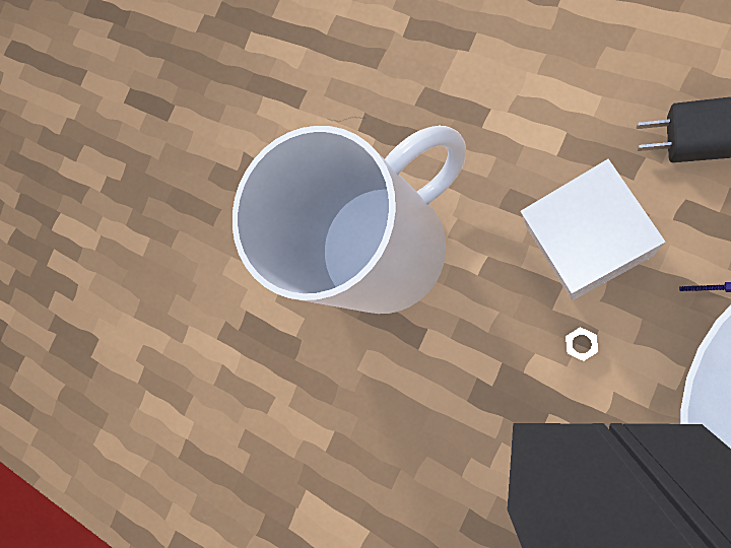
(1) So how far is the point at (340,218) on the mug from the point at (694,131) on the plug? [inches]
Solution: 8.1 inches.
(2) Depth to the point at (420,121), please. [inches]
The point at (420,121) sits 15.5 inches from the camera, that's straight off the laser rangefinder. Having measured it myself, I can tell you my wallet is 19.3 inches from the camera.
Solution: 15.5 inches.
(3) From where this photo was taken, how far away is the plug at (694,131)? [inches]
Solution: 12.5 inches.
